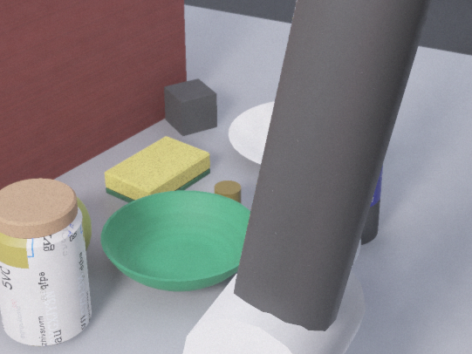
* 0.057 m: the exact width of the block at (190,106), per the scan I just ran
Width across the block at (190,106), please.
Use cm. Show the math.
Actual size ≈ 5.7 cm (given)
No estimate is needed, so the answer is 5.7 cm.
